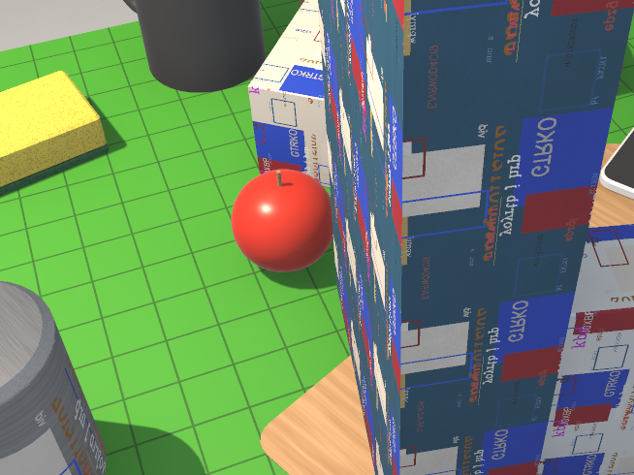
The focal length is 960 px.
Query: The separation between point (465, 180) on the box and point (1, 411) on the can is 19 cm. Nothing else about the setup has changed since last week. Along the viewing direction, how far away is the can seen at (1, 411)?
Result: Roughly 32.3 cm.
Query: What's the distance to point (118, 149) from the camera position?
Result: Roughly 54.4 cm.
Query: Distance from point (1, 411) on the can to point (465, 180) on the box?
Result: 19 cm.
